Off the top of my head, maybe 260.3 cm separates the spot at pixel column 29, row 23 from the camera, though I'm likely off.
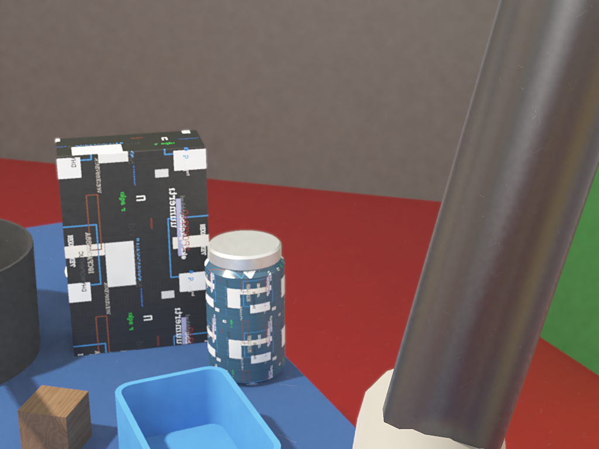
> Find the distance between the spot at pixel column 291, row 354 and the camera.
231.3 cm
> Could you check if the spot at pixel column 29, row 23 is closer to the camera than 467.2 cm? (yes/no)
Yes
